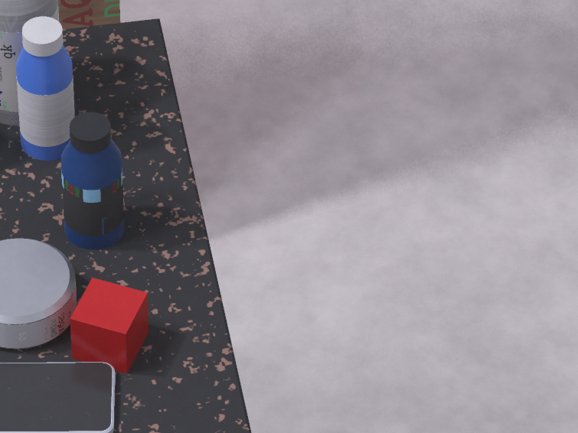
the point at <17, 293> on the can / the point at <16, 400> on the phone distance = 0.08m.
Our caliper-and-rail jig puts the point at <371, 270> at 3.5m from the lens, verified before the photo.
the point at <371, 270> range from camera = 3.5m.
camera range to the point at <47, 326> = 2.52m.
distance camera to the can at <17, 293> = 2.52m.
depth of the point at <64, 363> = 2.51m.
